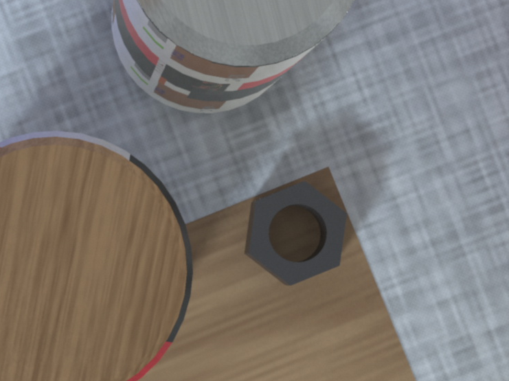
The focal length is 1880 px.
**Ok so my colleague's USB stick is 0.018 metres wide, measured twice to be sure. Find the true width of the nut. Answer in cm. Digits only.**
3

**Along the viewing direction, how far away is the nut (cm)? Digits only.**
52.6

